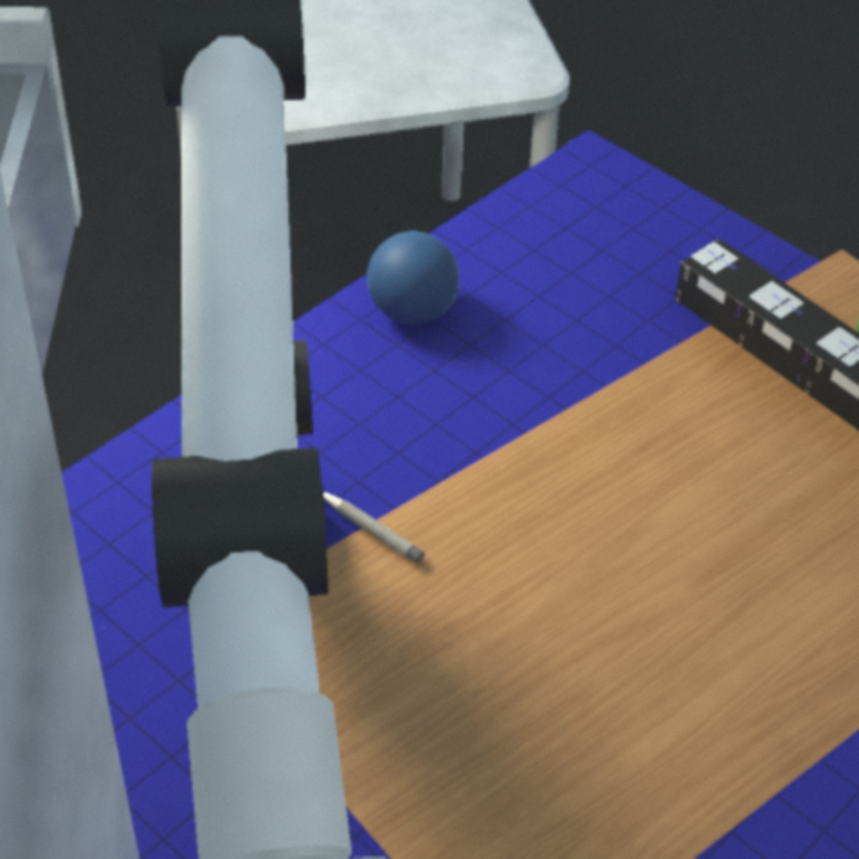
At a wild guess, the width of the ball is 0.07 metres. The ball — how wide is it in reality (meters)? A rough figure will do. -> 0.06 metres
